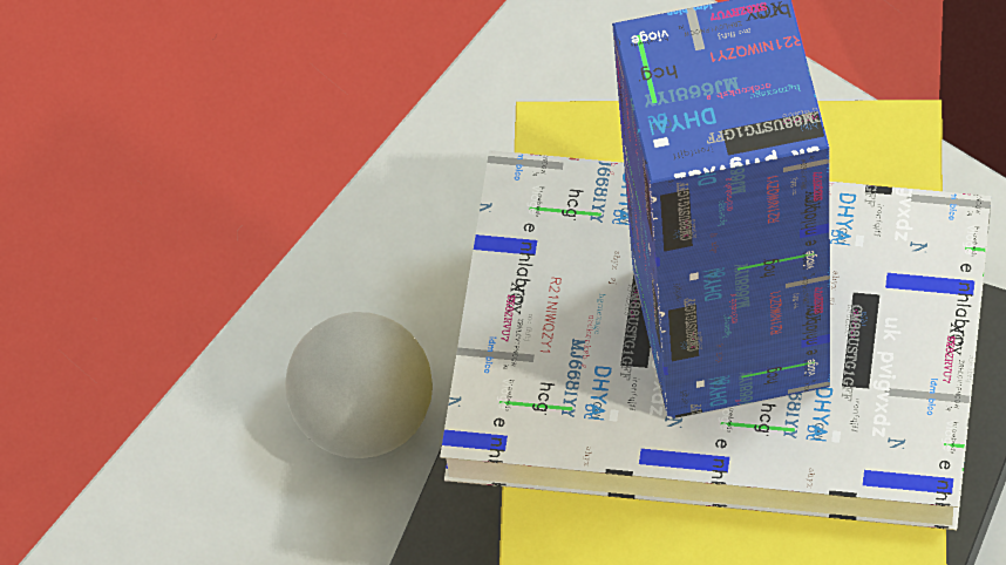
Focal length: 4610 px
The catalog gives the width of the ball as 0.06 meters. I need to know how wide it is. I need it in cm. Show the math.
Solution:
Real size ≈ 6.0 cm, as given
No estimate is needed, so the answer is 6.0 cm.
